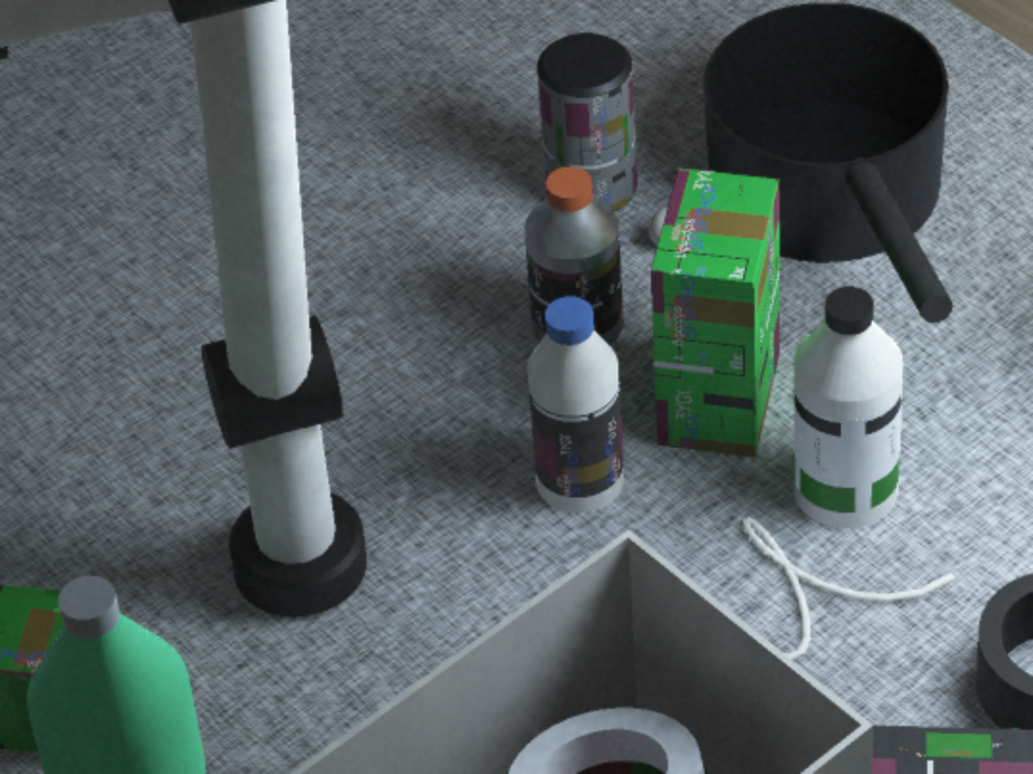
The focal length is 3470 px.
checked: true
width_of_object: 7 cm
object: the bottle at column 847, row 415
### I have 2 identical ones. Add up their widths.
That comes to 14 cm.

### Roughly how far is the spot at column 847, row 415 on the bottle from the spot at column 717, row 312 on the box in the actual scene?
I get 11 cm.

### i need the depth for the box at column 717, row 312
The depth is 228 cm.

